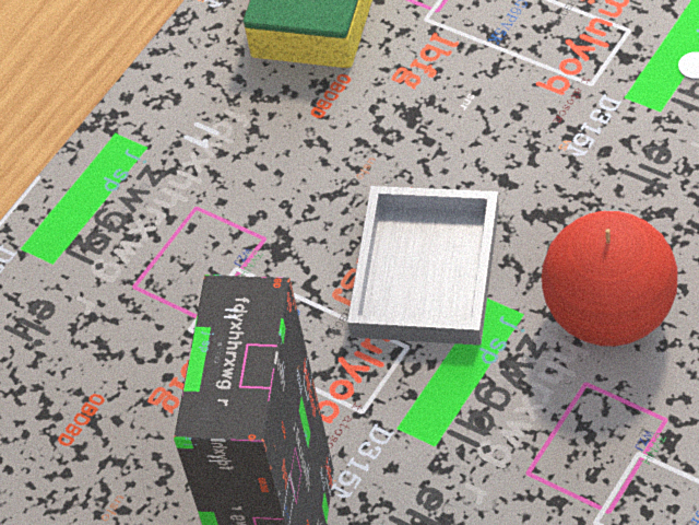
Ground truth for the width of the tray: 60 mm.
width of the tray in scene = 60 mm
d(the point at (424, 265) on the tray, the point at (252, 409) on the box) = 224 mm
